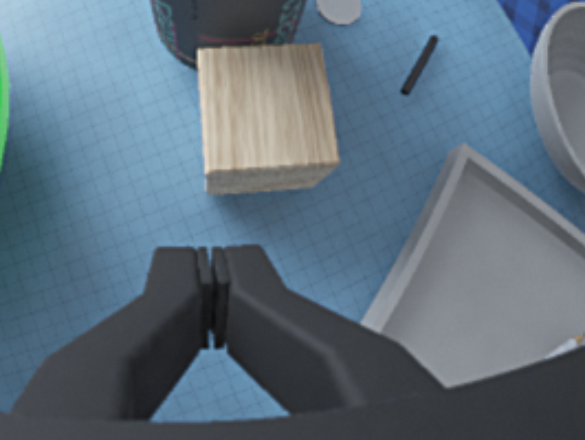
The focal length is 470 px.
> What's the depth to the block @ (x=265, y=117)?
Its depth is about 16.8 centimeters.
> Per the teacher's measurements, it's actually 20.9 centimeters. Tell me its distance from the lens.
20.9 centimeters from the camera.
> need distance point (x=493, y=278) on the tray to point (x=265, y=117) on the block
Straight line: 18 centimeters.
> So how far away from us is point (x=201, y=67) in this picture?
The depth is 20.7 centimeters.
